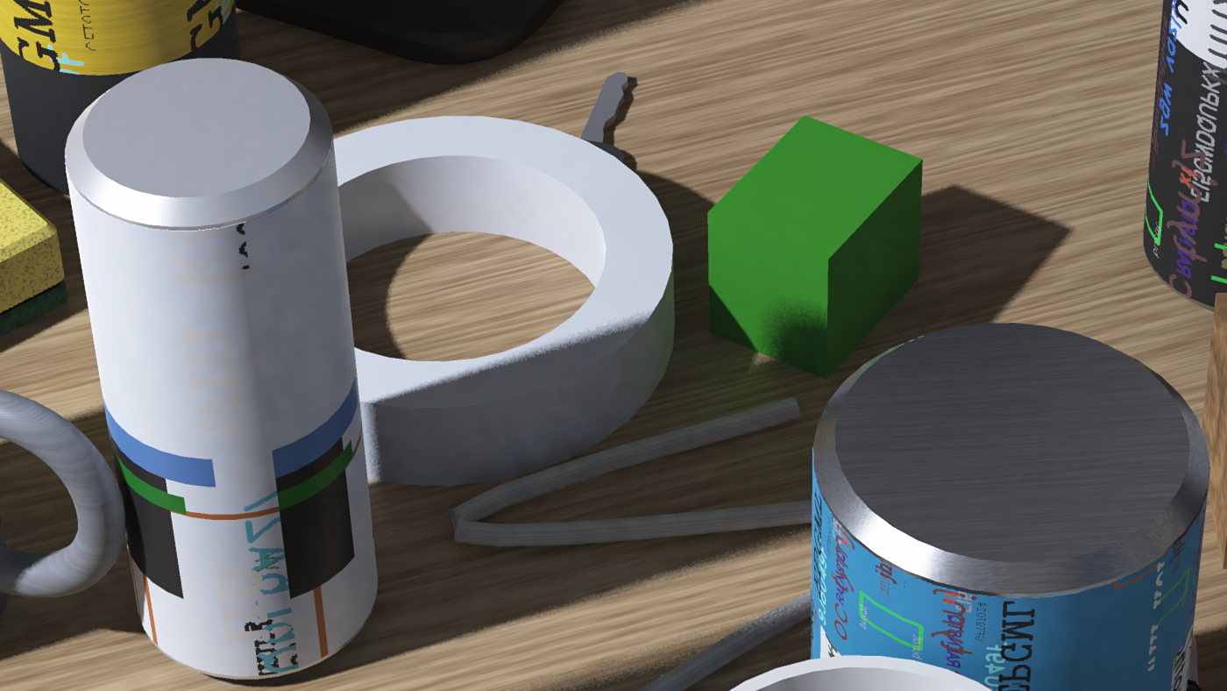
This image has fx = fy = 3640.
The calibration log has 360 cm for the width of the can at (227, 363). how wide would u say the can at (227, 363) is 360 cm can't be right. It looks like about 5.2 cm.
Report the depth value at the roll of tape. 82.6 cm
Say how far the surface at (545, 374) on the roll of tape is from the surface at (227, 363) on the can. 11.8 cm
